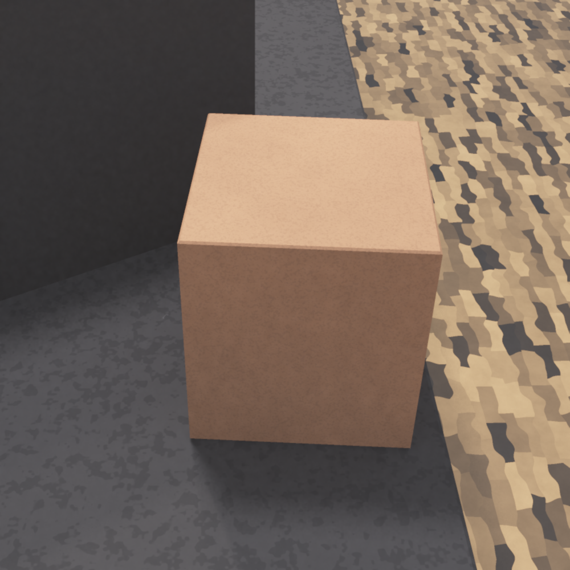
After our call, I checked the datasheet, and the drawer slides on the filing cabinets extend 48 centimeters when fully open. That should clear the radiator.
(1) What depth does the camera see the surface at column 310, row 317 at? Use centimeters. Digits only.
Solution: 31.1
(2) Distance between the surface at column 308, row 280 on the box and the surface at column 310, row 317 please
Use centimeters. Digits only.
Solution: 1.7
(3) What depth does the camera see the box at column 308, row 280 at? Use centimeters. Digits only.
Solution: 30.1
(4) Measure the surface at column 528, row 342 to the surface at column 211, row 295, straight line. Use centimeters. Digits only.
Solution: 160.7
